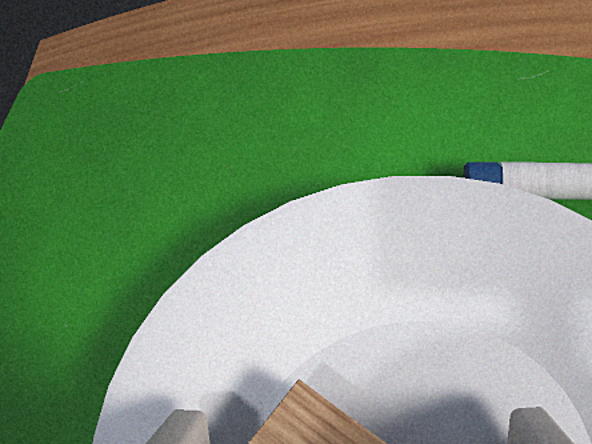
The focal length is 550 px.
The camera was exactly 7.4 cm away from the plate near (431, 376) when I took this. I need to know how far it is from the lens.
7.4 cm from the camera.
